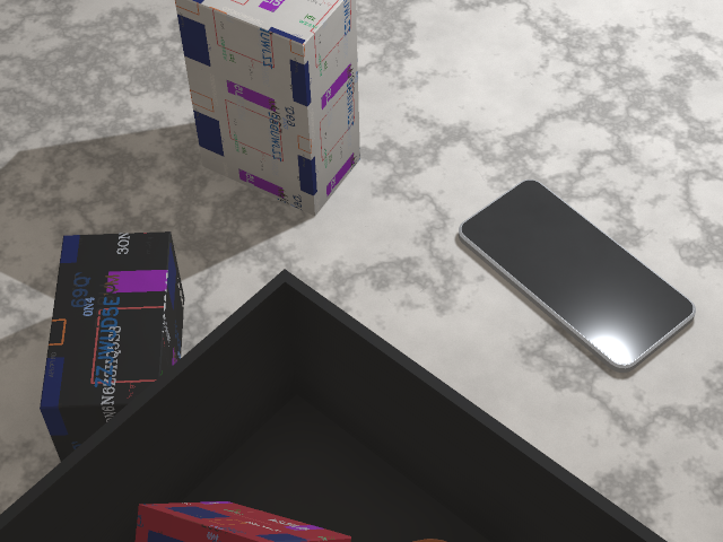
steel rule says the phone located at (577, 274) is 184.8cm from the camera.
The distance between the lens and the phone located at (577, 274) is 184.8cm.
